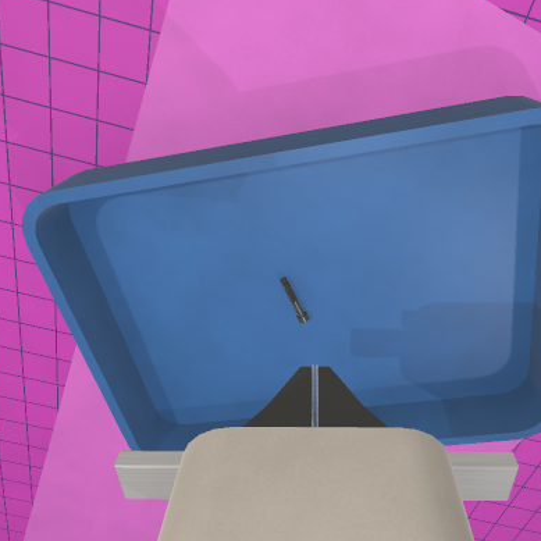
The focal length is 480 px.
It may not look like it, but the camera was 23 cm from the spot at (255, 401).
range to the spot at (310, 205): 18.4 cm
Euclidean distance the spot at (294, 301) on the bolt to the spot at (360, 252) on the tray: 3.4 cm
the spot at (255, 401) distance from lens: 23 cm
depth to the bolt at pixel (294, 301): 19.8 cm
